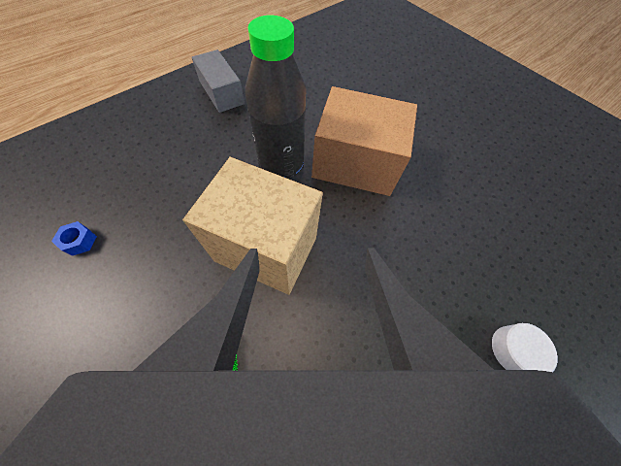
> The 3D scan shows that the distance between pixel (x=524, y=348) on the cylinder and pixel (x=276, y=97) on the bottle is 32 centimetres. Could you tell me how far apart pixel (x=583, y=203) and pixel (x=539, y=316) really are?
I get 18.6 centimetres.
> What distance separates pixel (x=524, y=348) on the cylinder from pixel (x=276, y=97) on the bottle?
That's given as 32 centimetres.
